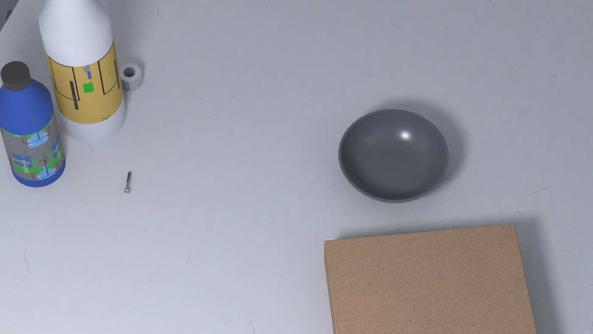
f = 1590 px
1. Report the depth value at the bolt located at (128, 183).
1.8 m
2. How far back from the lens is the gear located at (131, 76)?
1.86 m
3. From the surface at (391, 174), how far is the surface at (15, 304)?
0.44 m
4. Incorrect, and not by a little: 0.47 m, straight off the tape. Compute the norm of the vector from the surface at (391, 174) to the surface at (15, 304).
0.47 m
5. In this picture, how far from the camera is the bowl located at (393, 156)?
1.93 m
